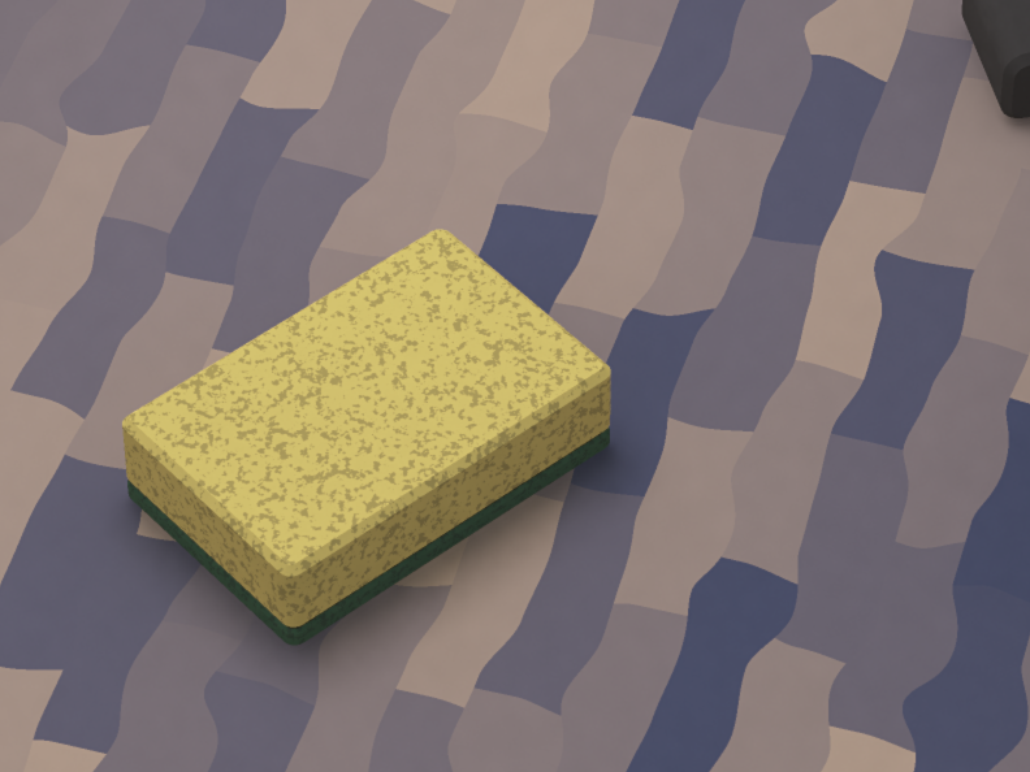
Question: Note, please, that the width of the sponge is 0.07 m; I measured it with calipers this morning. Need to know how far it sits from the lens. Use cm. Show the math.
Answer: Real size ≈ 7.0 cm (your figure)
Edge pixels: (294, 315), (446, 550)
Size in pixels = √((446 − 294)² + (550 − 315)²) = 280 px
Focal length ≈ 5100 px
Depth = focal length × real size ÷ size in pixels = 5100 × 7.0 ÷ 280 = 127.5 cm
